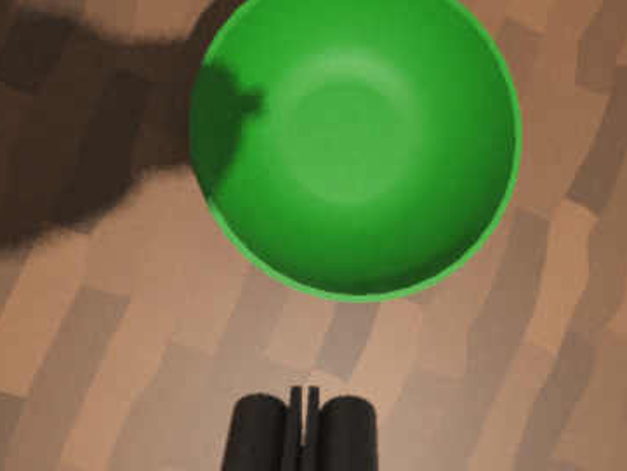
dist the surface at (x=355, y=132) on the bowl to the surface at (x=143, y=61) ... 100 mm
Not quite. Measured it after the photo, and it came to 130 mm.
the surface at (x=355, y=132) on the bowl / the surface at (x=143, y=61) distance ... 130 mm
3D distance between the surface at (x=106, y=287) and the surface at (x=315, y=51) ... 183 mm
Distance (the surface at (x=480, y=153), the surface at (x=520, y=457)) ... 199 mm
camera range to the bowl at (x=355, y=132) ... 417 mm
